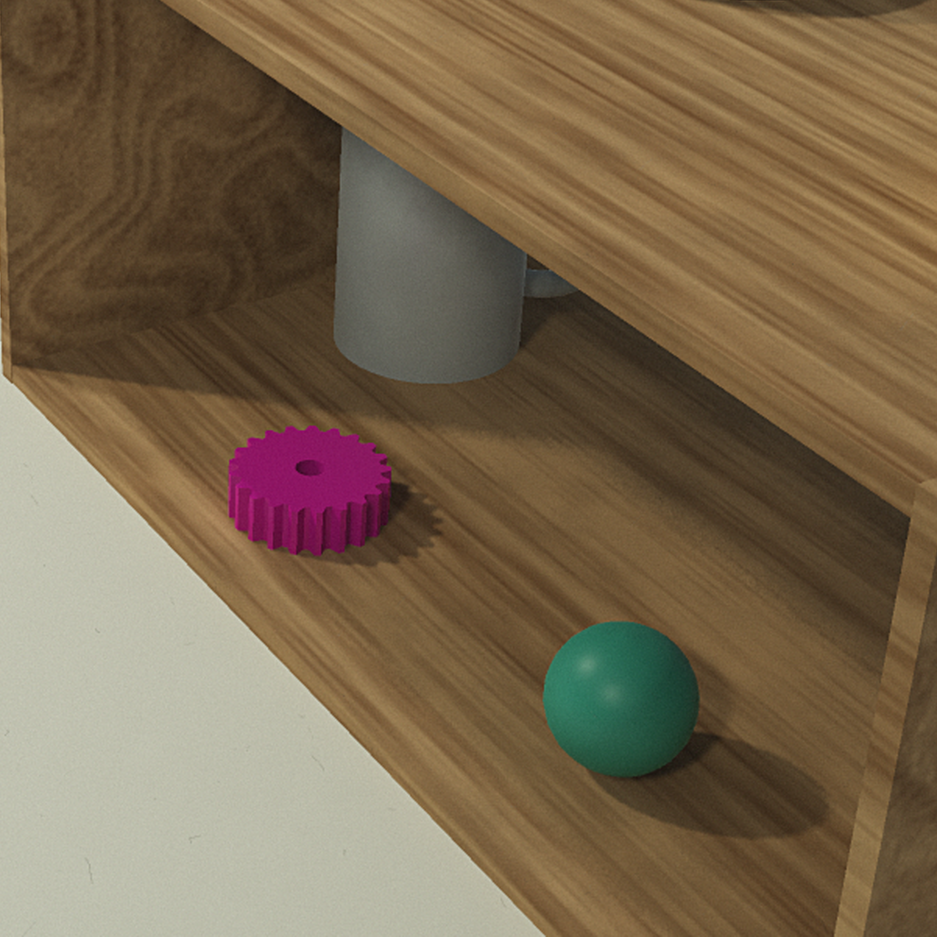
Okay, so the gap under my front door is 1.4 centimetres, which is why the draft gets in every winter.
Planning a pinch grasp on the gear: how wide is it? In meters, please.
0.051 metres.
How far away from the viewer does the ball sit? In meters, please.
0.657 metres.
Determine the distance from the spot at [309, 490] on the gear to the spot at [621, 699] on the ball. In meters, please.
0.152 metres.
